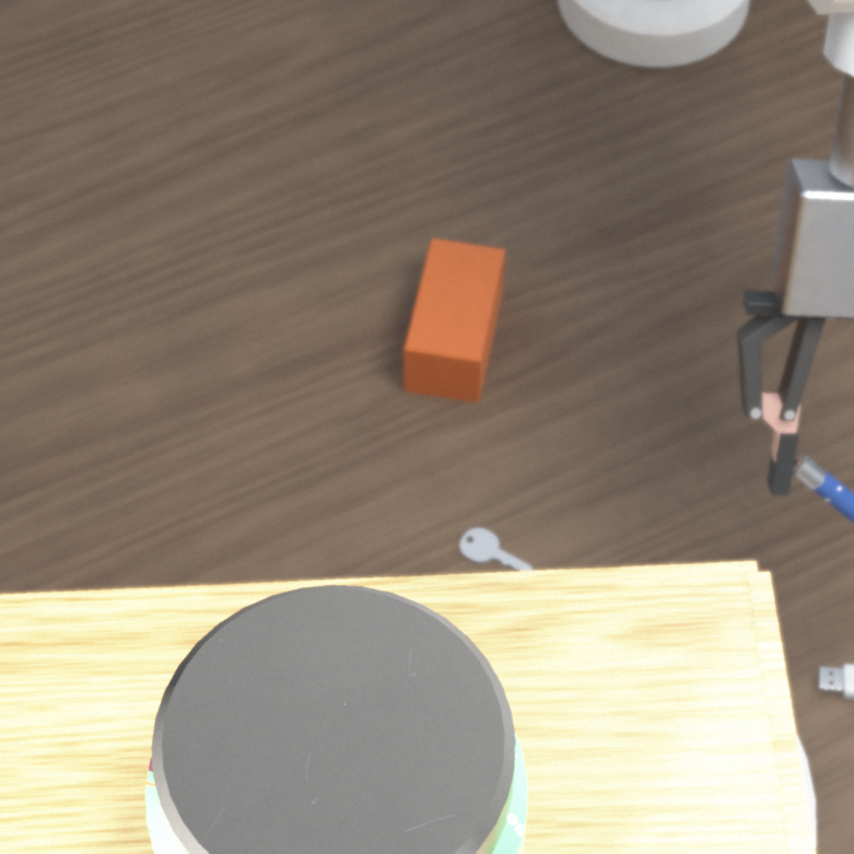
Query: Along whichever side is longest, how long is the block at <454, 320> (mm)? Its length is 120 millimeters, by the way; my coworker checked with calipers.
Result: 120 millimeters.
